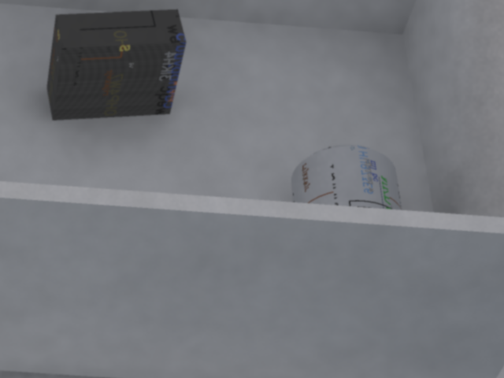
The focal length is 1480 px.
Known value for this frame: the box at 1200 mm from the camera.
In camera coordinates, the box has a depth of 1200 mm.
